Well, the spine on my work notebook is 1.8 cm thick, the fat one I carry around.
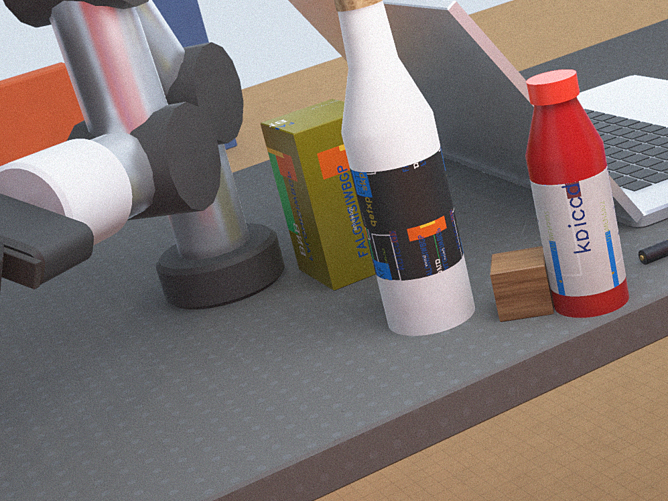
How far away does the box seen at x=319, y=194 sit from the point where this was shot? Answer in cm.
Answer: 85.7 cm
